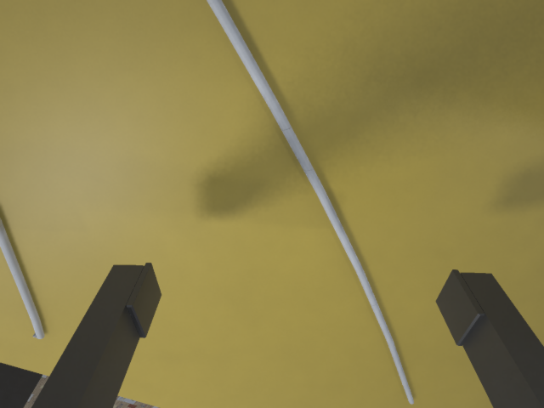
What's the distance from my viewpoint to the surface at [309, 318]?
186 mm

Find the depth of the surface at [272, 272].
164 mm

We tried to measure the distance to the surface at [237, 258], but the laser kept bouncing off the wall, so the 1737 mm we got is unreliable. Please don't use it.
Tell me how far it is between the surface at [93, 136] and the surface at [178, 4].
59 mm

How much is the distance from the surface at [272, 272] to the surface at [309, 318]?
46 mm

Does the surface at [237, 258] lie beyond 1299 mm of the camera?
no

